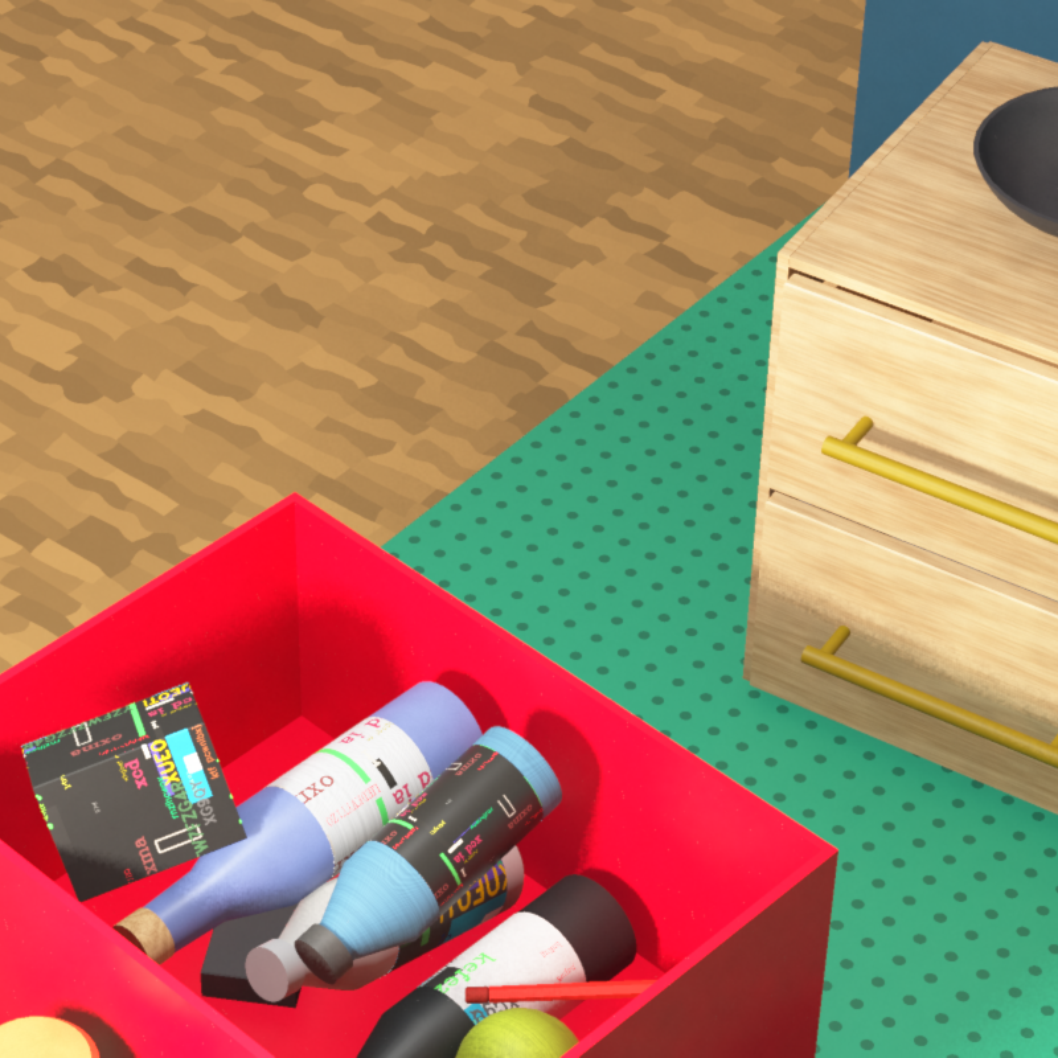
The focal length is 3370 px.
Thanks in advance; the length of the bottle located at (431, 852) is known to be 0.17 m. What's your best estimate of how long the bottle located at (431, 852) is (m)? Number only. 0.17
